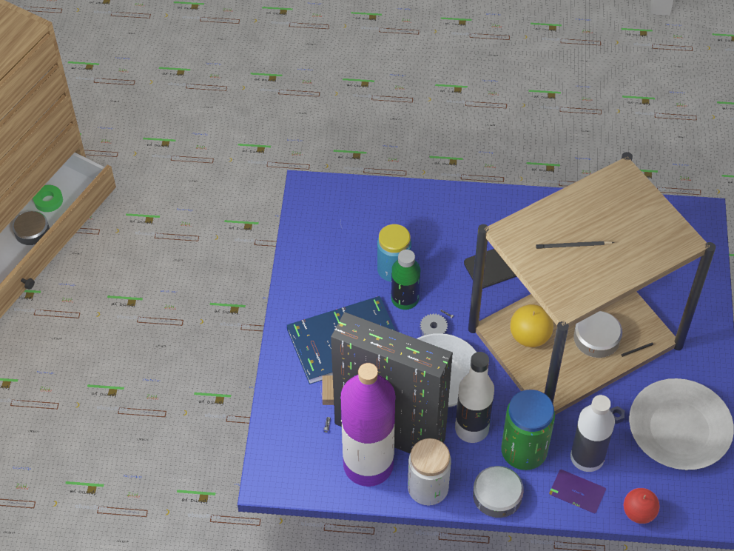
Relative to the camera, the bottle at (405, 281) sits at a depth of 2.6 meters.
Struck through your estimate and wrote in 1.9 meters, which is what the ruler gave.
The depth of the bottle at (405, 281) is 1.9 meters.
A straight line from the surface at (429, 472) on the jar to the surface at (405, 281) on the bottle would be 0.3 meters long.
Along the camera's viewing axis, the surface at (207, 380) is 2.4 meters out.
